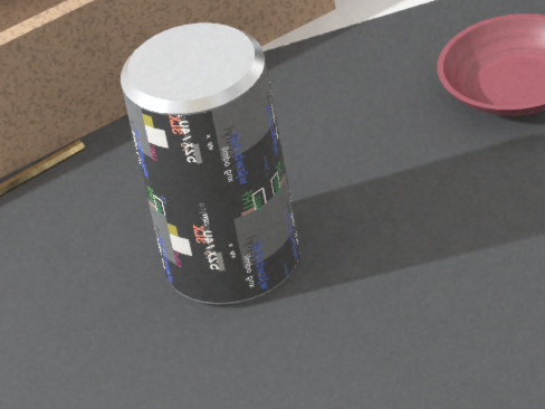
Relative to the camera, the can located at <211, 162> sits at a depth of 112 cm.
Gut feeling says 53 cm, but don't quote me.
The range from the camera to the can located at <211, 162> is 112 cm.
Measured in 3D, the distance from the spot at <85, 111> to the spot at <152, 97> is 19 cm.
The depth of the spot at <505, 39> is 129 cm.
